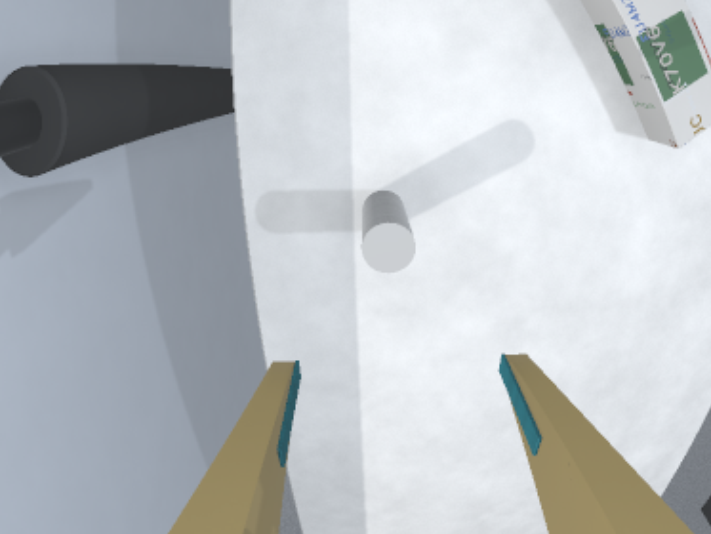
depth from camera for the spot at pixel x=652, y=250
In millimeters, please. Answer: Roughly 316 mm.
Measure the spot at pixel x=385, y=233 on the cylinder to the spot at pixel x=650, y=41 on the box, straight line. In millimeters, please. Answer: Roughly 220 mm.
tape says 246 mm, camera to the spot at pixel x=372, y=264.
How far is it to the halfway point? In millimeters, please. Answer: 123 mm.
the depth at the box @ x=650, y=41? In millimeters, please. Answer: Roughly 213 mm.
